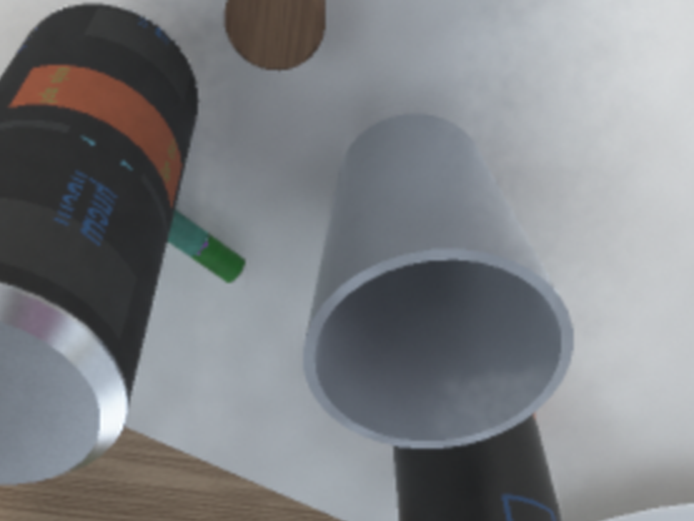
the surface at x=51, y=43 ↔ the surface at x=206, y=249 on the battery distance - 8.8 centimetres
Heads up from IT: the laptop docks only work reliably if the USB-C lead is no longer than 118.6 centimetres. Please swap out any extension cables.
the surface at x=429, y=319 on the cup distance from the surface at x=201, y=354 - 10.4 centimetres
